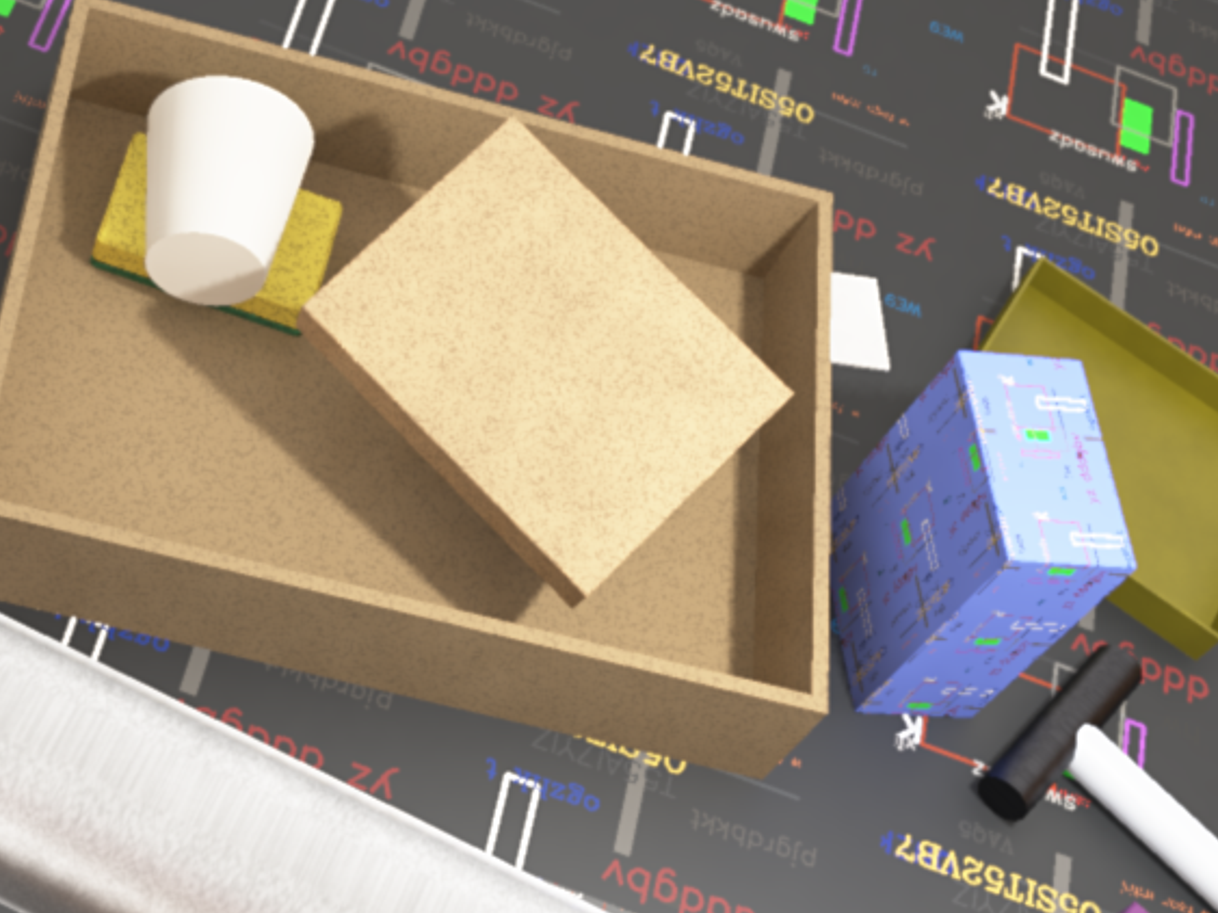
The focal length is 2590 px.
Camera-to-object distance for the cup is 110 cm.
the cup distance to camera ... 110 cm.
